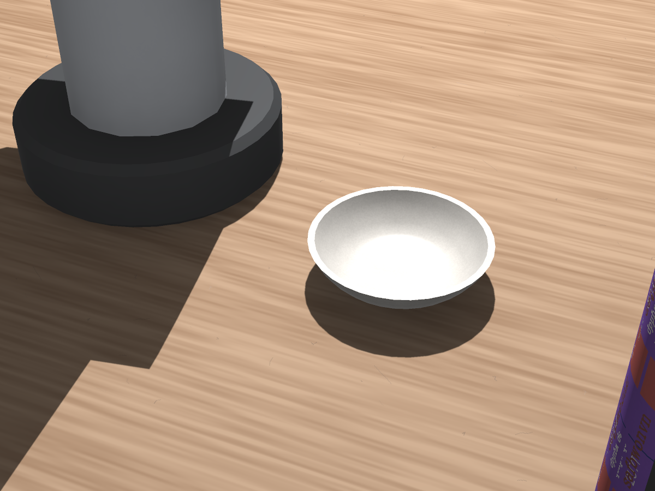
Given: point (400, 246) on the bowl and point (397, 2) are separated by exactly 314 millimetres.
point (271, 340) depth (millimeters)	446
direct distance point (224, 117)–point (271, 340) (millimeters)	144
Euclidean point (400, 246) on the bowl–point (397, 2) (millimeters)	314
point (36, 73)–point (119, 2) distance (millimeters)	209
